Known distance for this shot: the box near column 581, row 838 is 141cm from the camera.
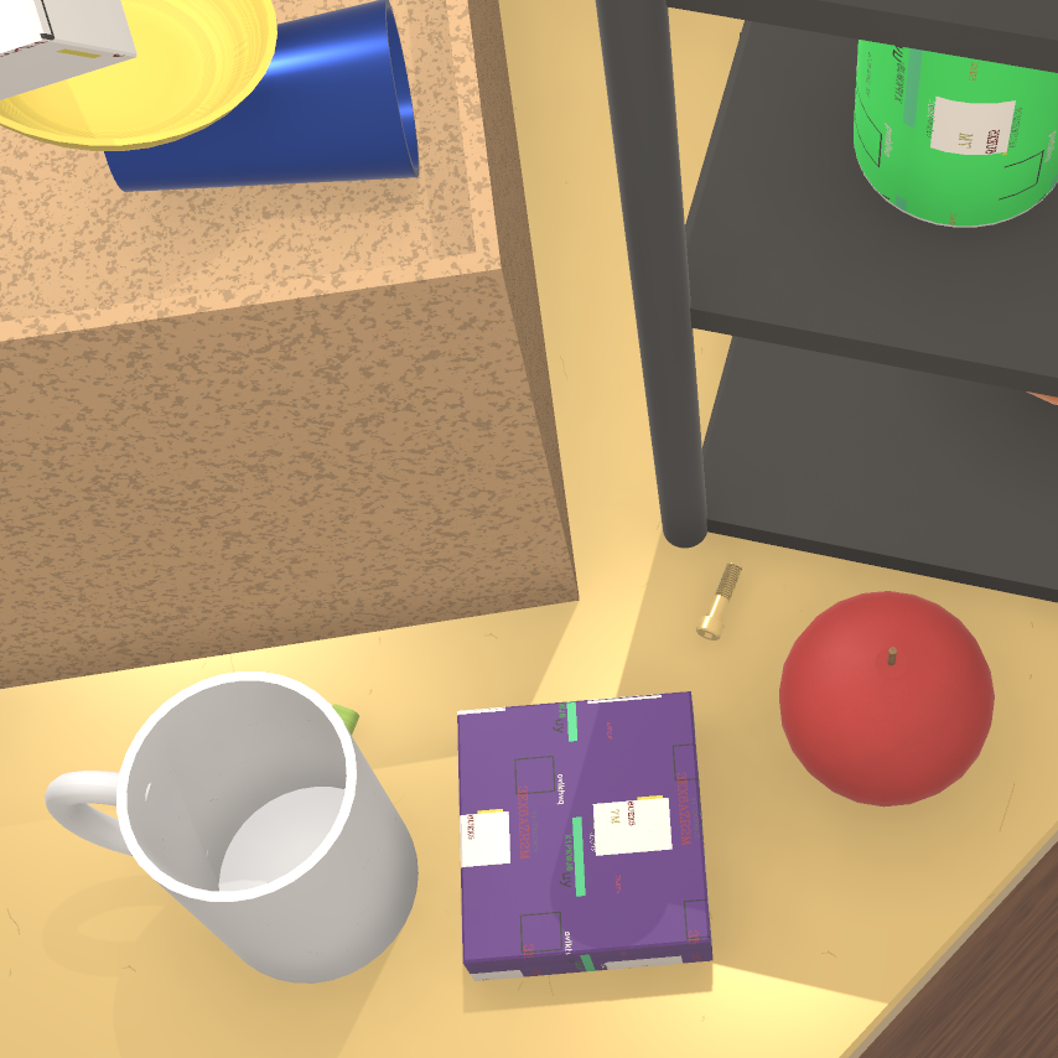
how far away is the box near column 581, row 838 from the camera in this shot 141cm
